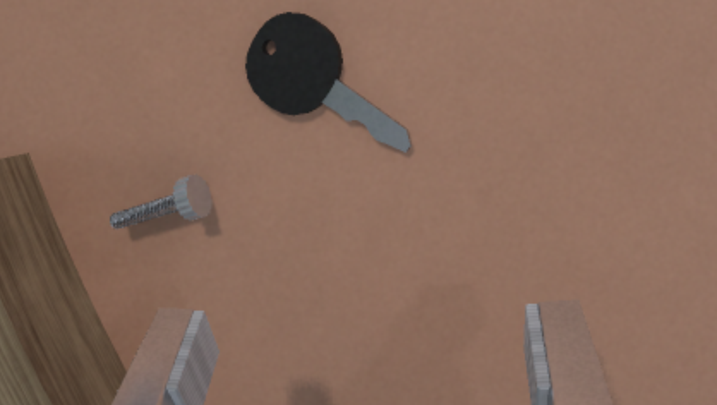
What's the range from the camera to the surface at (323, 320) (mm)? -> 185 millimetres
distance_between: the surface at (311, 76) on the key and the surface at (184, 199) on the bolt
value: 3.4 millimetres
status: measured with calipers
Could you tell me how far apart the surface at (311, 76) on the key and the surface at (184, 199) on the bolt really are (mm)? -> About 47 millimetres, going by the photo. Is 3.4 millimetres a typo?
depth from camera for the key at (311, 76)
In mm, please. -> 169 millimetres
